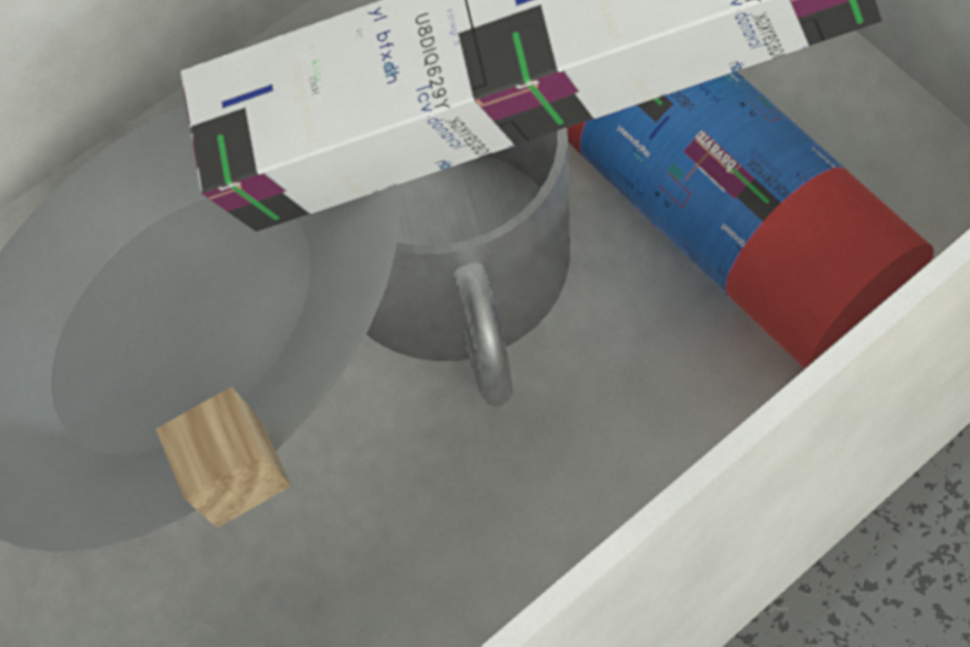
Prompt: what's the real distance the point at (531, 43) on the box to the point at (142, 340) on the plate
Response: About 6.6 in

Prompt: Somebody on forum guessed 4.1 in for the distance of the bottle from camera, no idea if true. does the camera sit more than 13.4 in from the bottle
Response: Yep

